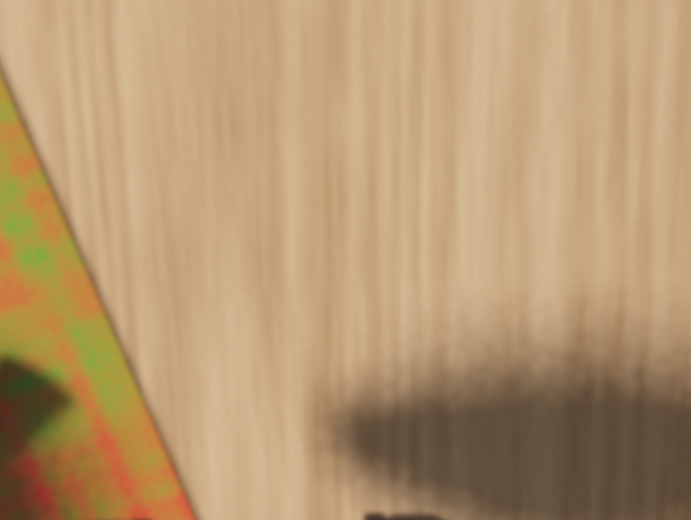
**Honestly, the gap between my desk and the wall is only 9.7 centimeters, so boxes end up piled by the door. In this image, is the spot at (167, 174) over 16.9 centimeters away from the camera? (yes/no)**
no

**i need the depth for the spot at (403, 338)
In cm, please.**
15.3

